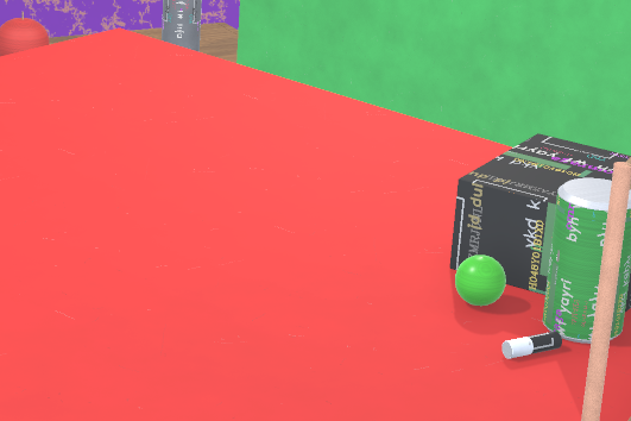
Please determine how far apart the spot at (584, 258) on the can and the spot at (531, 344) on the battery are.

Roughly 0.3ft.

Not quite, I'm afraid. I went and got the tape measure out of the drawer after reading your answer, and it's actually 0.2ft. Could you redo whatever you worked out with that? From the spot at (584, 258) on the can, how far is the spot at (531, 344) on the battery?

0.2ft.

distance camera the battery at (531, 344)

Roughly 3.9ft.

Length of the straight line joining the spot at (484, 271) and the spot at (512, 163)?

Roughly 0.4ft.

